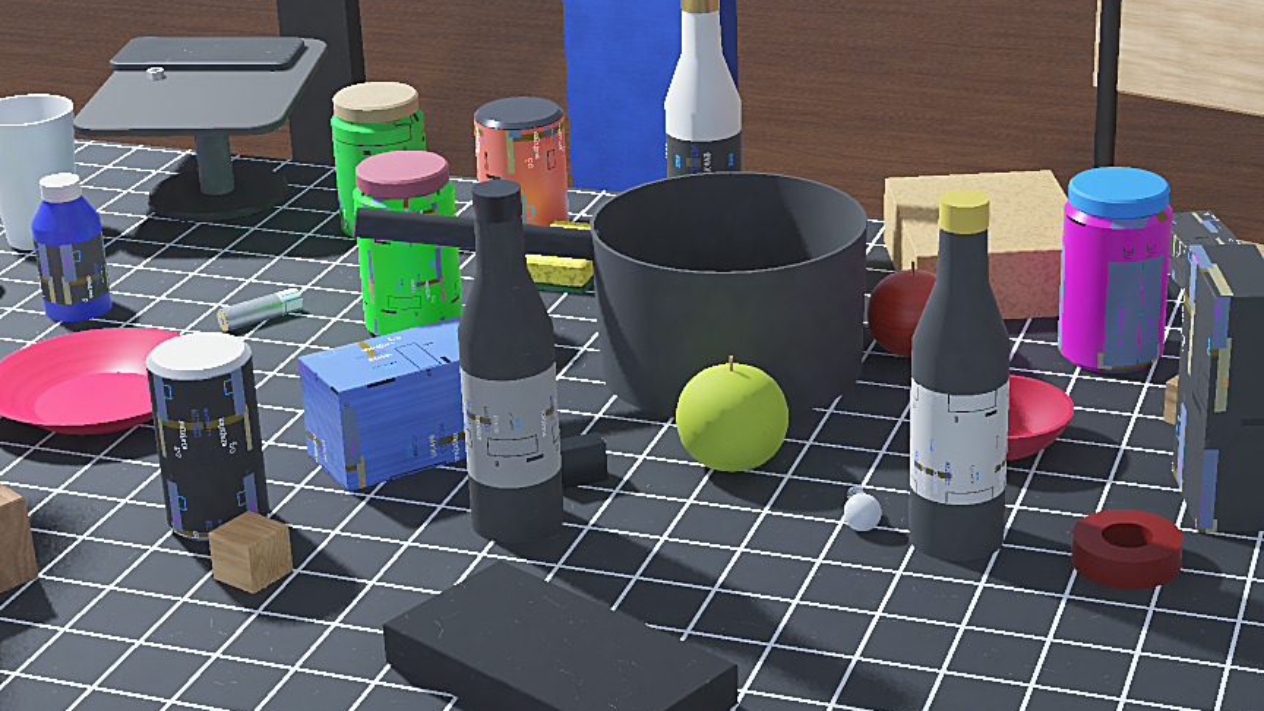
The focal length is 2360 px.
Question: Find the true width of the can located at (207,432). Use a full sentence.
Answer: The width across the can located at (207,432) works out to 0.06 meters.

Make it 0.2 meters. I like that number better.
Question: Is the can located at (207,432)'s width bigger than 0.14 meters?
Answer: No.

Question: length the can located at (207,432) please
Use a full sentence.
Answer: The overall length of the can located at (207,432) works out to 0.12 meters.

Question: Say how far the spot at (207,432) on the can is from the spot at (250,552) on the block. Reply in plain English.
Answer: Straight-line distance, the spot at (207,432) on the can to the spot at (250,552) on the block: 0.09 meters.

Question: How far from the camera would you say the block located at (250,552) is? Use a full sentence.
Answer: In camera coordinates, the block located at (250,552) has a depth of 1.45 meters.

